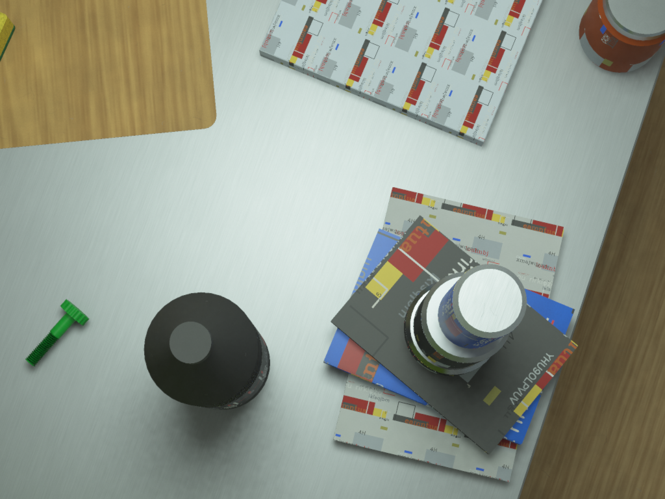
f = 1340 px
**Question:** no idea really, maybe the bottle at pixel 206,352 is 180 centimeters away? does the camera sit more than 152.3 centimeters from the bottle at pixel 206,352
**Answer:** nope

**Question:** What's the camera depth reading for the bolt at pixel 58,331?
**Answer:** about 124.9 centimeters

